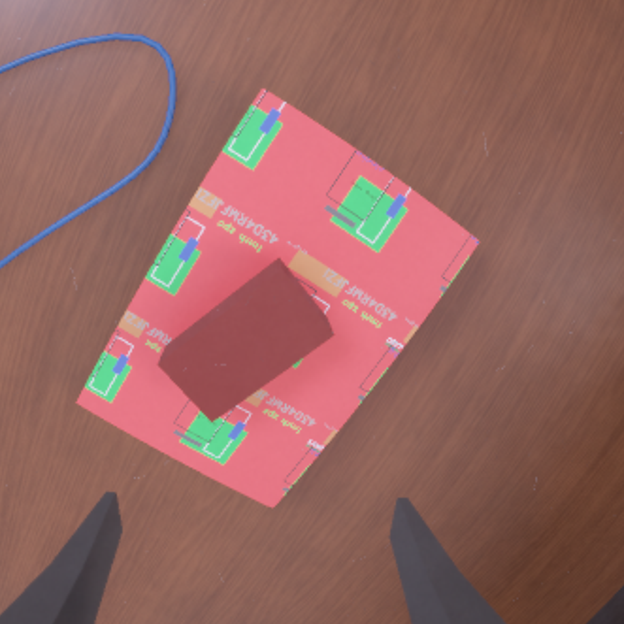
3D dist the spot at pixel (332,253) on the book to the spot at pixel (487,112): 114 mm
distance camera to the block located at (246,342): 218 mm
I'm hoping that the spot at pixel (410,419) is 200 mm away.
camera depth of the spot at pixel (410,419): 297 mm
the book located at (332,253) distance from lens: 232 mm
